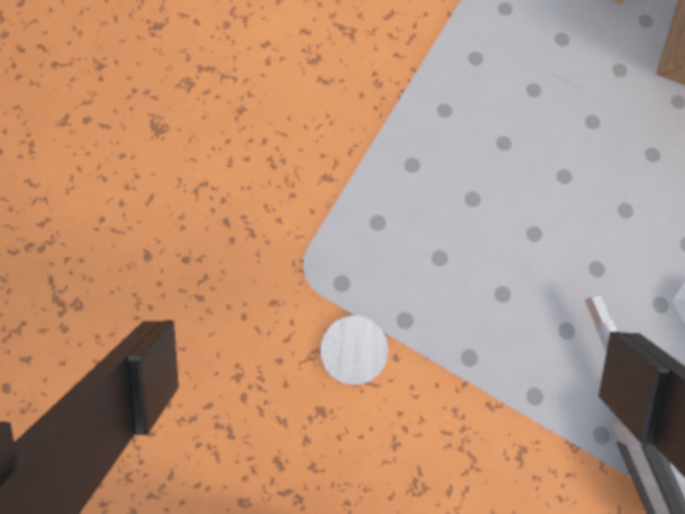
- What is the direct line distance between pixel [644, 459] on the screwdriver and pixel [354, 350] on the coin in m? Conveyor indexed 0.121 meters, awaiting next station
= 0.105
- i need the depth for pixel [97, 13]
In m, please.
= 0.213
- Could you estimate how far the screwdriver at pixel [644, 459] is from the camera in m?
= 0.16
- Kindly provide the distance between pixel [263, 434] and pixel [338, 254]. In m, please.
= 0.072
